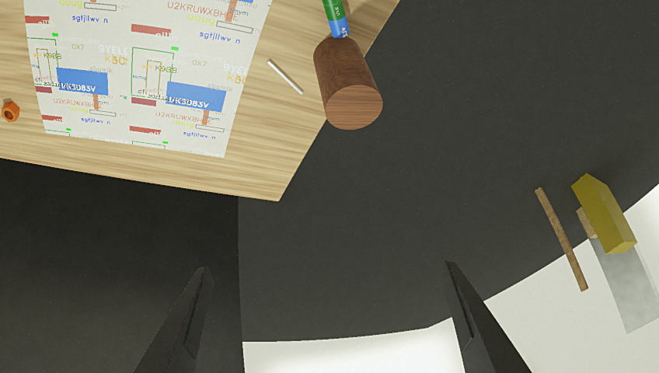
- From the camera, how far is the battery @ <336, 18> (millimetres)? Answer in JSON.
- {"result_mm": 222}
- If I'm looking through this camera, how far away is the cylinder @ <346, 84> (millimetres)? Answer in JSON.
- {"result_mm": 210}
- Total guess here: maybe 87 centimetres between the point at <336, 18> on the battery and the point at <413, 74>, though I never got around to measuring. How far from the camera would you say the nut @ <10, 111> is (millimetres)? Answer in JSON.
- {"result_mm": 212}
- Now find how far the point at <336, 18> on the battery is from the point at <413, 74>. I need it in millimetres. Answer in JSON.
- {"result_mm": 893}
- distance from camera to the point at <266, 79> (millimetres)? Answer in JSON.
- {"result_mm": 274}
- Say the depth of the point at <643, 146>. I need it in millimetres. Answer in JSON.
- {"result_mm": 1681}
